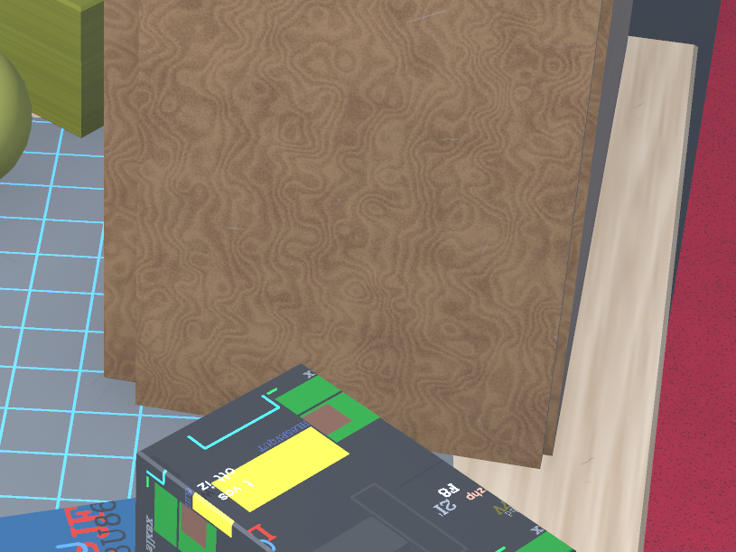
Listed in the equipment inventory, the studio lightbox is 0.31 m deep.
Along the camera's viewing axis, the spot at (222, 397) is 0.918 m out.
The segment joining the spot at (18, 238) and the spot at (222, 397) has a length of 0.139 m.
